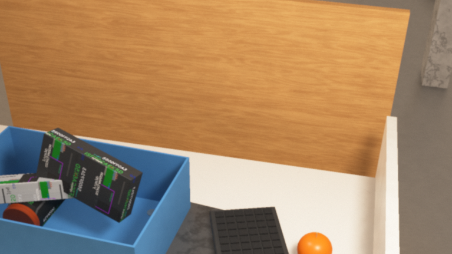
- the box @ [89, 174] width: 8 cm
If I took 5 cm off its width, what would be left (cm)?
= 3
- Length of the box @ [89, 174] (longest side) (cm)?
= 15.2
